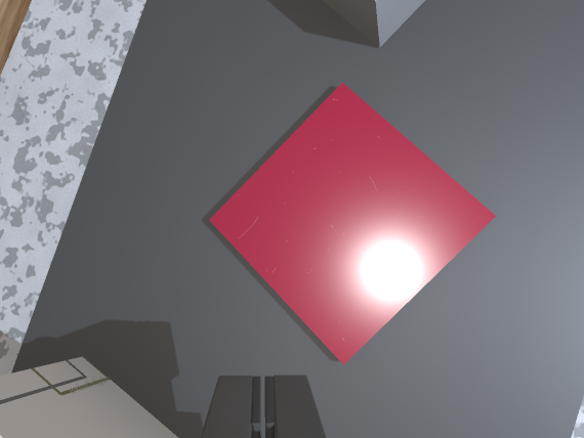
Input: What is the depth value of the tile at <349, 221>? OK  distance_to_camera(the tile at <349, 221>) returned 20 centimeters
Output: 20 centimeters
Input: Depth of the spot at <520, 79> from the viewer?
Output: 20 centimeters
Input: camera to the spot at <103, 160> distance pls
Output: 23.3 centimeters
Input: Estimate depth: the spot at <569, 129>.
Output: 19.5 centimeters
